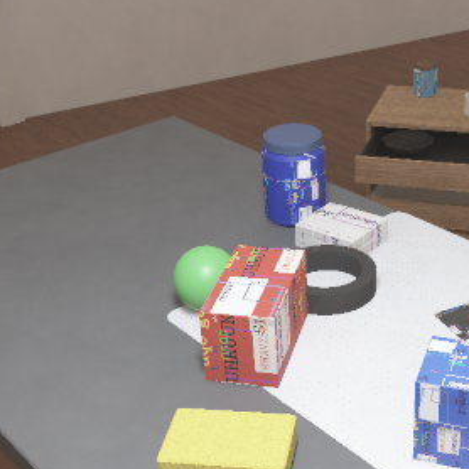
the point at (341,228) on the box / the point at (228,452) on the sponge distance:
384 mm
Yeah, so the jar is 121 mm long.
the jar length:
121 mm
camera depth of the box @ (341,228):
1021 mm
